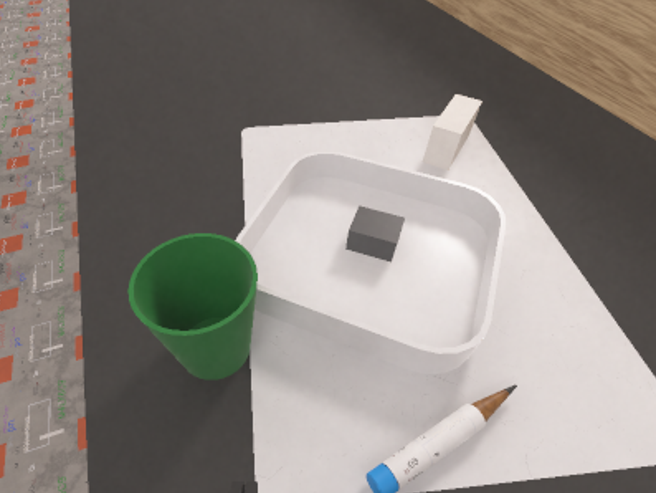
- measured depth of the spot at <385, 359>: 30.2cm
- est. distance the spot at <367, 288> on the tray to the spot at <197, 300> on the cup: 14.3cm
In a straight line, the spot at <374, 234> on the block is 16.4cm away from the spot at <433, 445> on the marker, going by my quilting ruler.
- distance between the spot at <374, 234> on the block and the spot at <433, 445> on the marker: 16.4cm
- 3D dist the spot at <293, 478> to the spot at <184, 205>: 26.4cm
